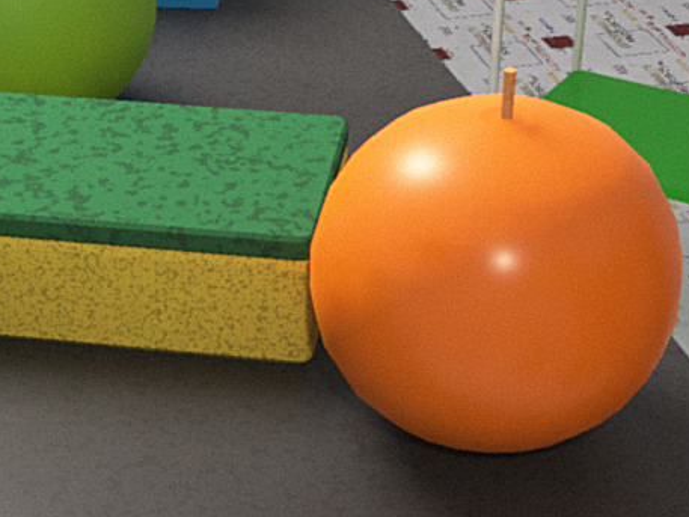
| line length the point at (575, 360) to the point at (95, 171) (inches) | 5 |
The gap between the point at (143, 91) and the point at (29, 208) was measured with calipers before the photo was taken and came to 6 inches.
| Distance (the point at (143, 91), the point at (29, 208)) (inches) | 6 |
